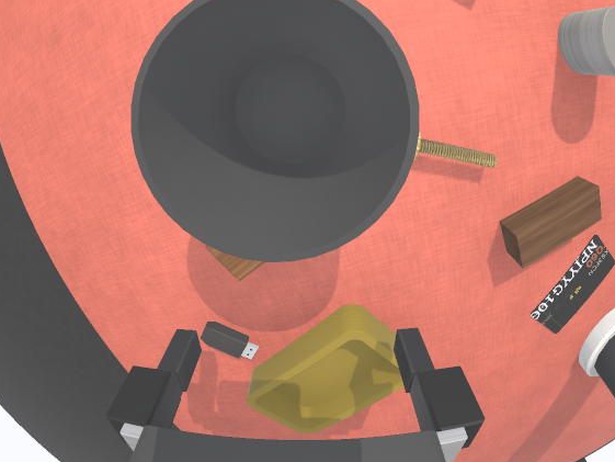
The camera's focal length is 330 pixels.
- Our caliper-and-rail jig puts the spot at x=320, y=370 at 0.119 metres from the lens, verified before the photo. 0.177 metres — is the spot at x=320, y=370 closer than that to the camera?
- yep
